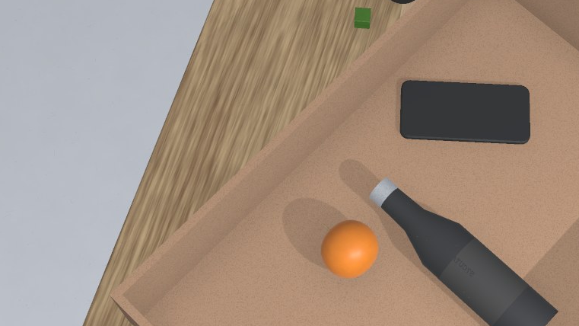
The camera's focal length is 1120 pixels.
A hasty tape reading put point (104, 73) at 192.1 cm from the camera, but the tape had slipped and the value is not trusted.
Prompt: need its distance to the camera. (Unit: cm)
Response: 215.2

